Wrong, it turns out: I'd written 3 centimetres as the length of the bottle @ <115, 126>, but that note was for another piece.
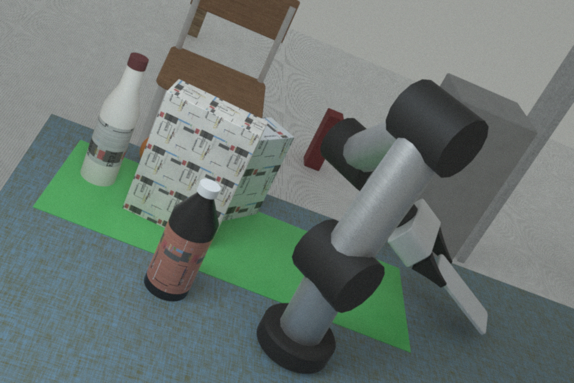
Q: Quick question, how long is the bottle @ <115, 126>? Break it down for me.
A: Distance from the camera ≈ 119.4 cm
Edge pixels: (95, 184), (140, 54)
Apparent span = sqrt((140 - 95)^2 + (184 - 54)^2) = 138 px
Focal length ≈ 740 px
Actual span = distance from the camera * apparent span / focal length = 119.4 * 138 / 740 = 22.3 cm
